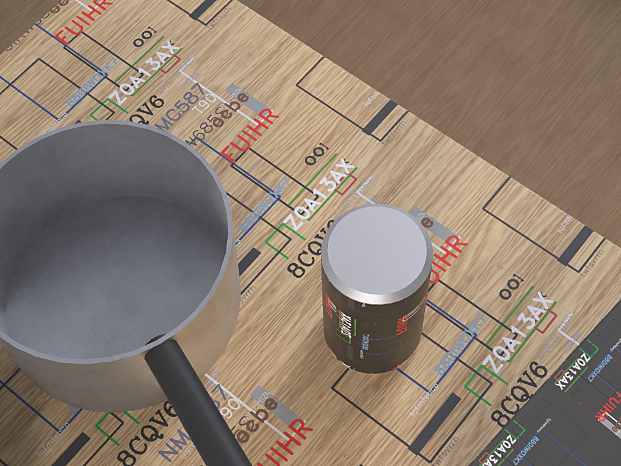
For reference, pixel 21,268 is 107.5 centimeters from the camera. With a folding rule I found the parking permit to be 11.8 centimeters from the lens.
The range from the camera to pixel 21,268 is 107.5 centimeters.
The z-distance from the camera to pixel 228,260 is 93.9 centimeters.
